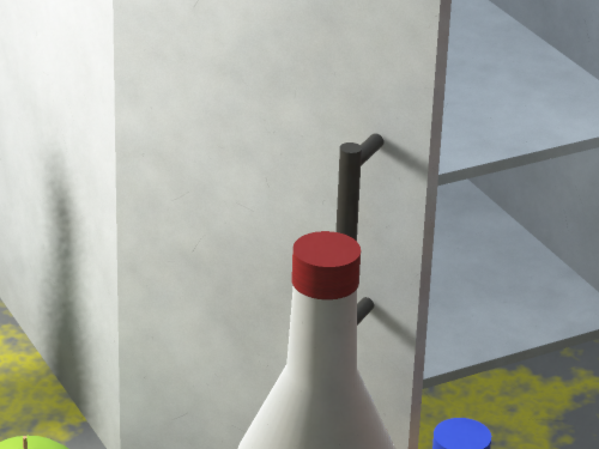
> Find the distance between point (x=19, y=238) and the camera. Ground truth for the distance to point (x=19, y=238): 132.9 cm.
That's 132.9 cm.
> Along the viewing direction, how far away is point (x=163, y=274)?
The depth is 113.2 cm.
